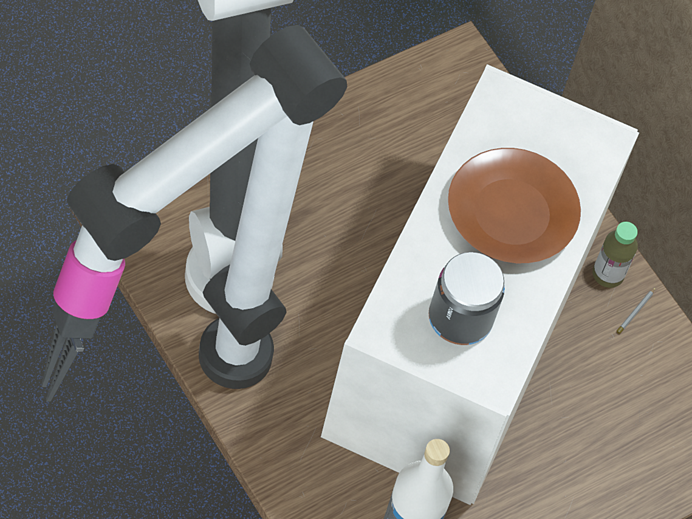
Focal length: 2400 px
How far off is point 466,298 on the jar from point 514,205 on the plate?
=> 0.25 meters
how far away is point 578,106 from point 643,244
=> 0.87 meters
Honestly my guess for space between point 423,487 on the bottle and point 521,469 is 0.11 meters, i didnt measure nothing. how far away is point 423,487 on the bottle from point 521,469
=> 0.32 meters
